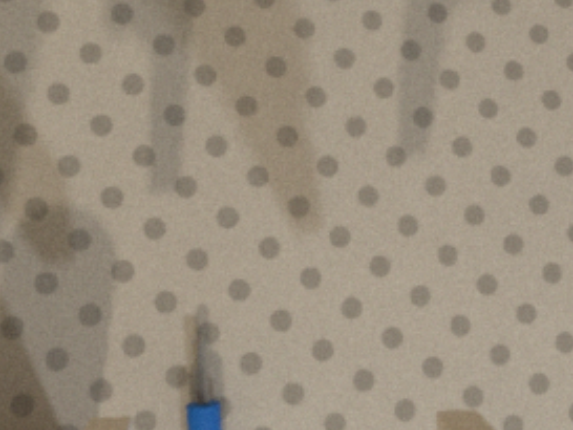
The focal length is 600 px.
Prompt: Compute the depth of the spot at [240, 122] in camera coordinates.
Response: Its depth is about 18.1 centimetres.

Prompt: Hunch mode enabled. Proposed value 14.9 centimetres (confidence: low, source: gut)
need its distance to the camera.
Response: Estimated at 18.1 centimetres.

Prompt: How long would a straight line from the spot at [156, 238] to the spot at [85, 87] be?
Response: About 5 centimetres.

